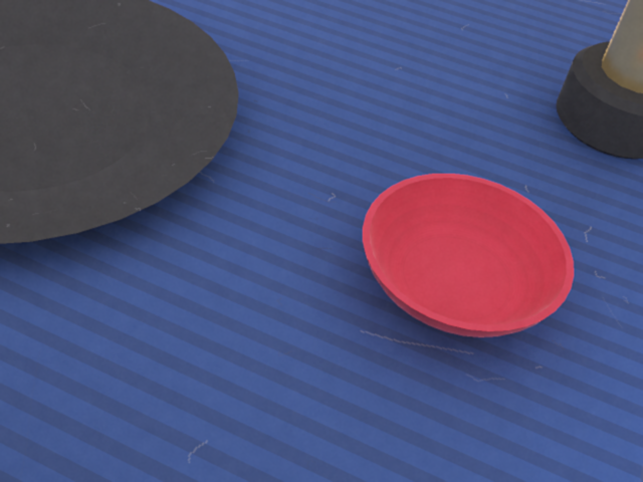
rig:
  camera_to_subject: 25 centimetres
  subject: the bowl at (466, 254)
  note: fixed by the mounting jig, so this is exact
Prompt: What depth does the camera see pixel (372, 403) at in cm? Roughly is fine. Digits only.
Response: 21

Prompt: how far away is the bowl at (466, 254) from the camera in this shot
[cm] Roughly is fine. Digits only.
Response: 25

